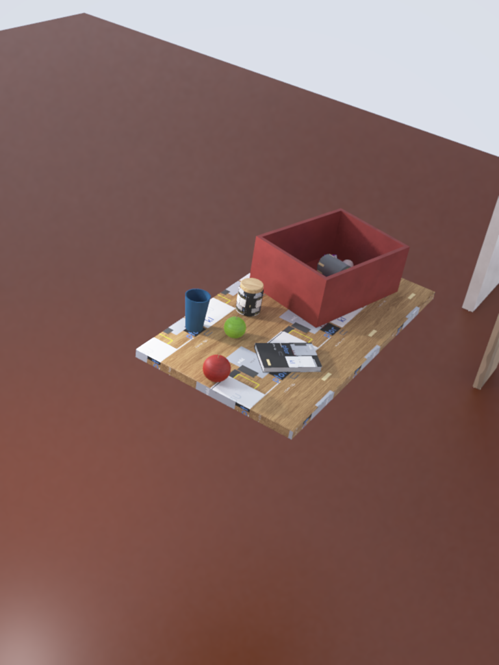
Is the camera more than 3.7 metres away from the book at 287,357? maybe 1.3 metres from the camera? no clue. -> no
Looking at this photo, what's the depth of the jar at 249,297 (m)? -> 2.6 metres
